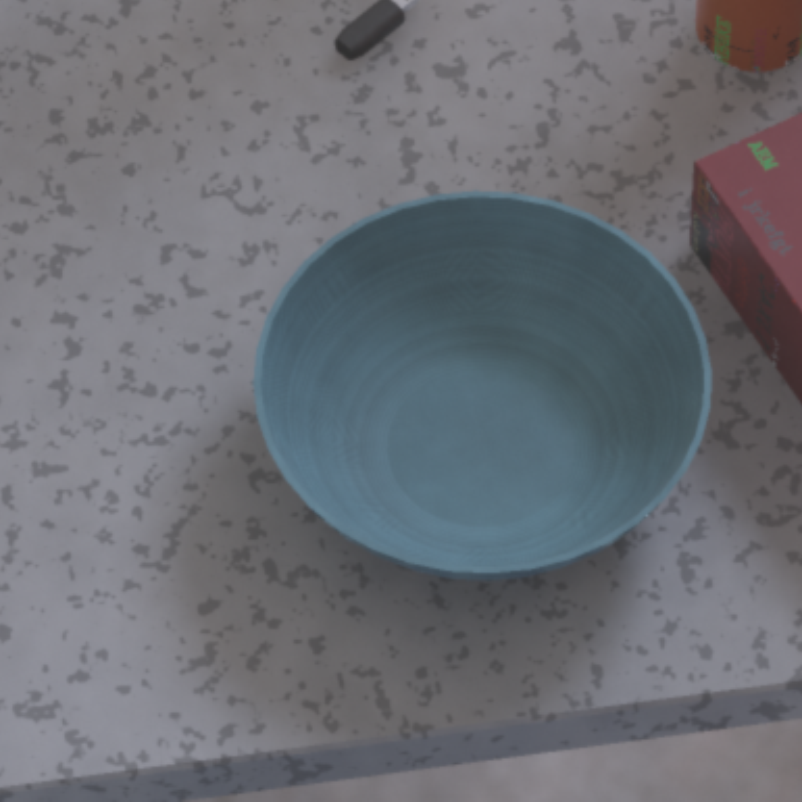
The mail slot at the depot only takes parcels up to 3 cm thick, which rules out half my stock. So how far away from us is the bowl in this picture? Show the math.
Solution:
Real span ≈ 18.9 cm
Endpoints: (255, 386), (709, 386)
Span in pixels = 709 - 255 = 454 px
Focal length ≈ 6300 px
Distance from the camera = focal length * real span / span in pixels = 6300 * 18.9 / 454 = 262.3 cm
